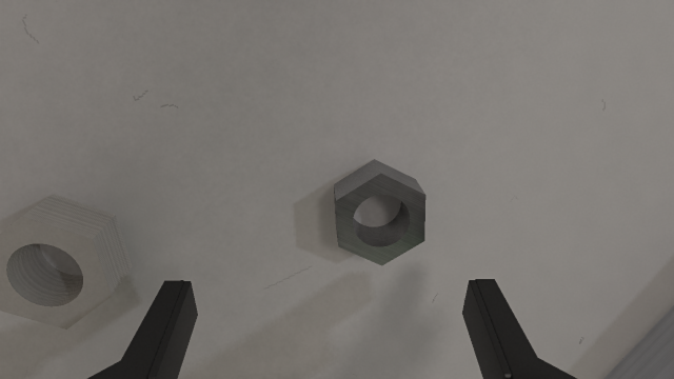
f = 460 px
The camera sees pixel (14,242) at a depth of 0.13 metres.
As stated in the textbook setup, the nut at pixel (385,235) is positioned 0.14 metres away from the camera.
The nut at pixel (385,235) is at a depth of 0.14 metres.
